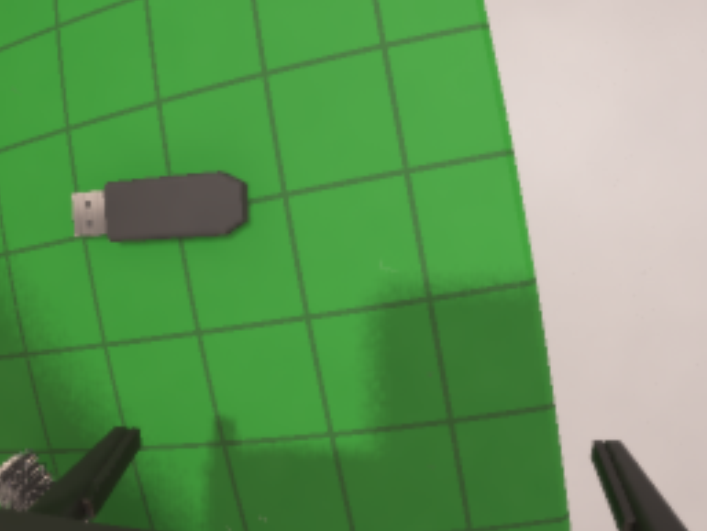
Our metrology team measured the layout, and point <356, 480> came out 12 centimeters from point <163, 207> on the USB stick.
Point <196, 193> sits 23.8 centimeters from the camera.
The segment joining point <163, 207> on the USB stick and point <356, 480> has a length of 12 centimeters.
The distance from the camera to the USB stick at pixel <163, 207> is 24.2 centimeters.
